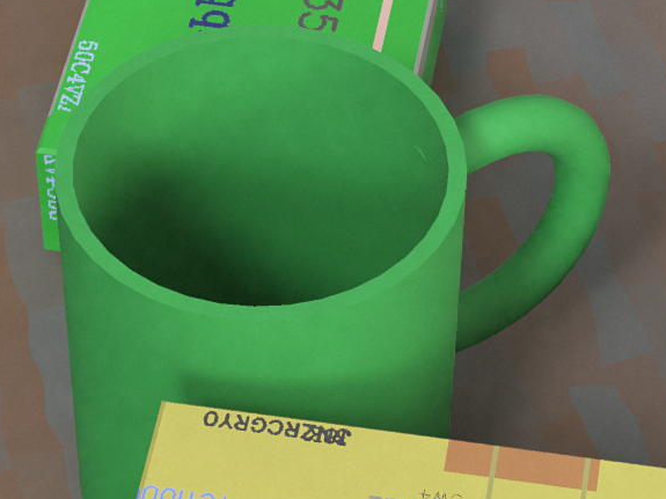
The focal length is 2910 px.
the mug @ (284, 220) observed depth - 531 millimetres.
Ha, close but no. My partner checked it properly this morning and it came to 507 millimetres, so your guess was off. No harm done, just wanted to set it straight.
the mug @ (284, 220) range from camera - 507 millimetres.
